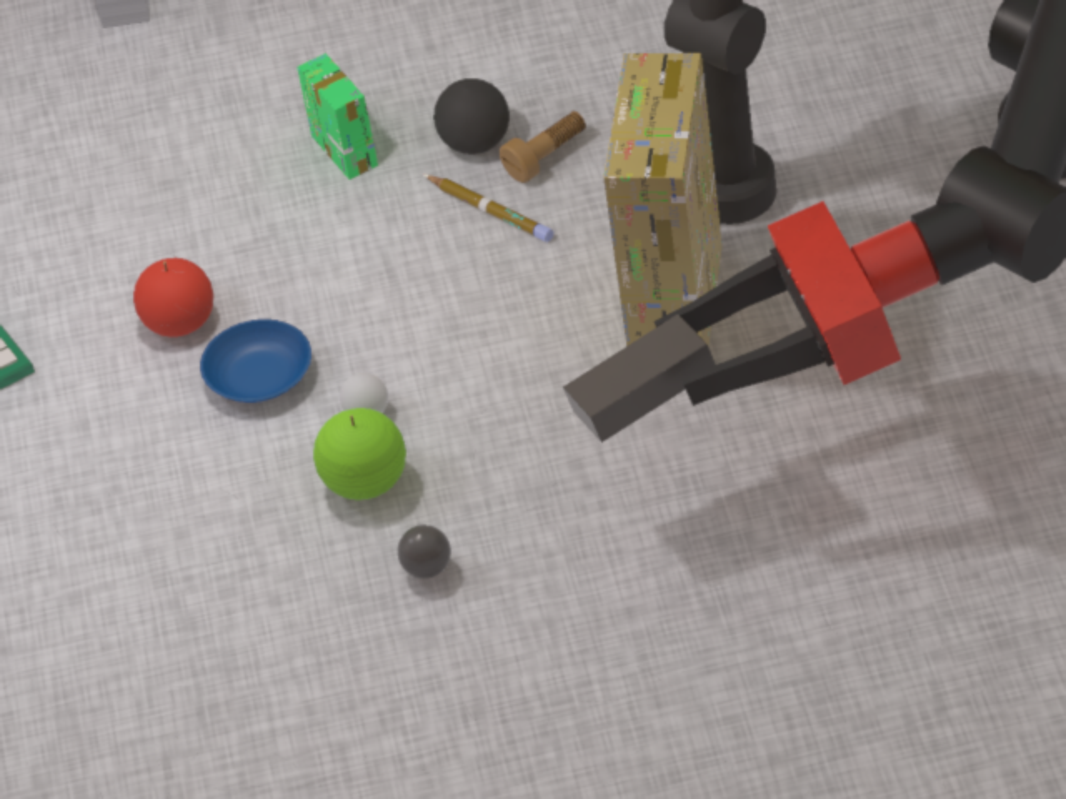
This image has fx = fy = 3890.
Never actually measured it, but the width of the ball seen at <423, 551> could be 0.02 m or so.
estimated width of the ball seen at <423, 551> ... 0.04 m
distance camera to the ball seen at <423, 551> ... 3.05 m
